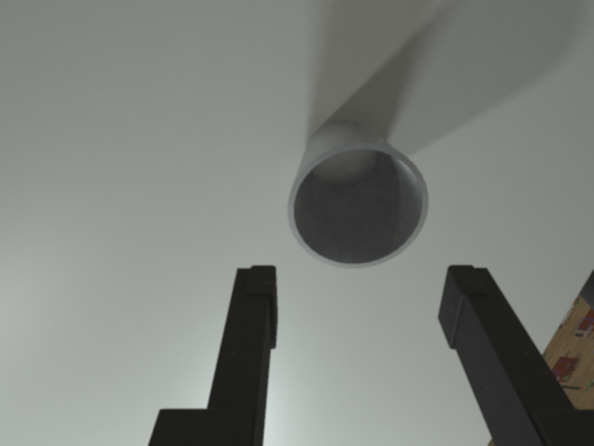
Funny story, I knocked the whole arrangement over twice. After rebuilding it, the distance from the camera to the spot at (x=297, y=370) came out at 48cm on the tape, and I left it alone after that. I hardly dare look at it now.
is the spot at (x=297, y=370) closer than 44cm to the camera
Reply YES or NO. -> NO
